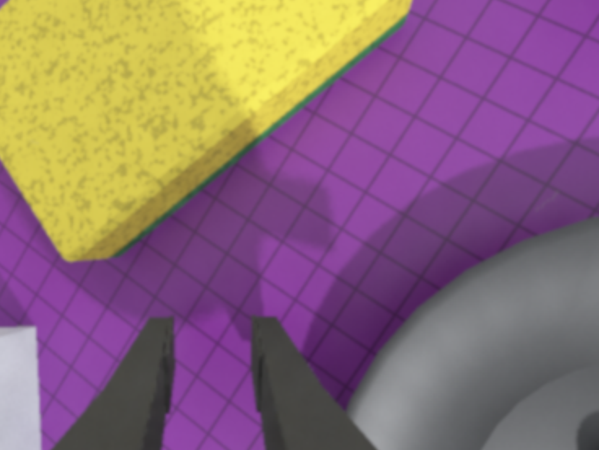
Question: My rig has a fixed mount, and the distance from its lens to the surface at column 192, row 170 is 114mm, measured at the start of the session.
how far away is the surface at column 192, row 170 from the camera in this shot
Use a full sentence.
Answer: The camera is separated from the surface at column 192, row 170 by 114mm.

